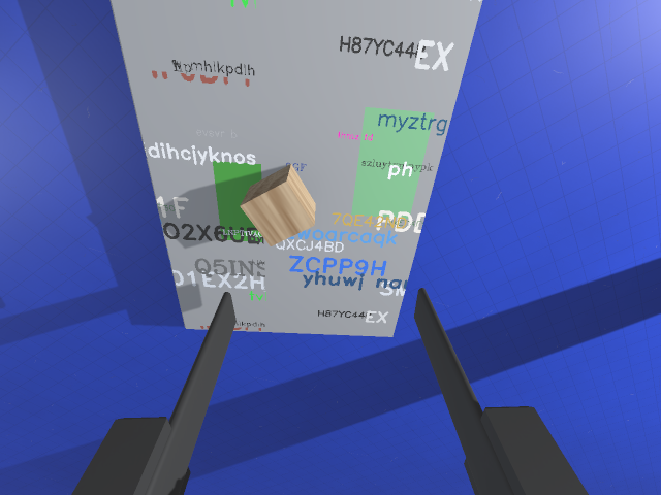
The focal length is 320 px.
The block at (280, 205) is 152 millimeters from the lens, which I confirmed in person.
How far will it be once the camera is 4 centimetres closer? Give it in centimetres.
11.2
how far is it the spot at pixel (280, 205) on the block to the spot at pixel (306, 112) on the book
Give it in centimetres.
4.7
